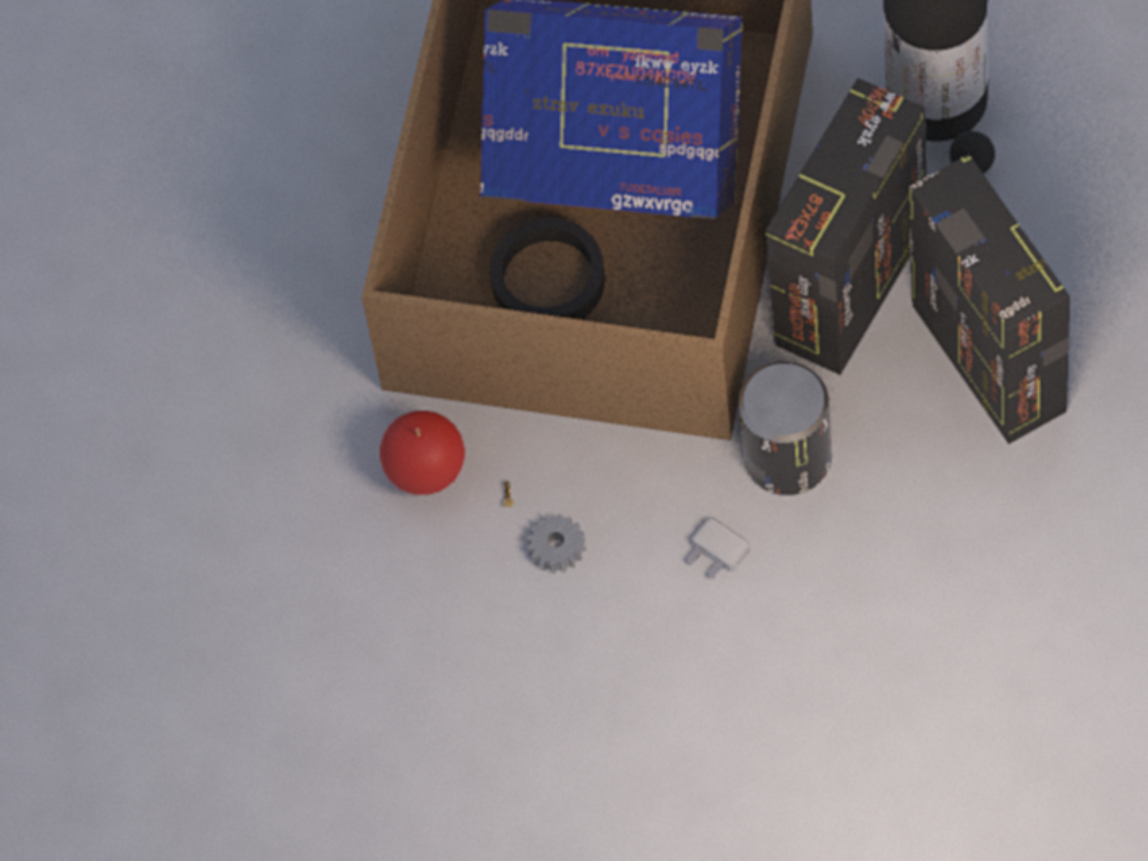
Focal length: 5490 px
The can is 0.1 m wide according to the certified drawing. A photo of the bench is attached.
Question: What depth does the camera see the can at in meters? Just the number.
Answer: 6.26

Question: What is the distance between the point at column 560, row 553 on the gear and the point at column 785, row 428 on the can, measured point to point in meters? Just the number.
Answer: 0.31

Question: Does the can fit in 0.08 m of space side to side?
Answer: no

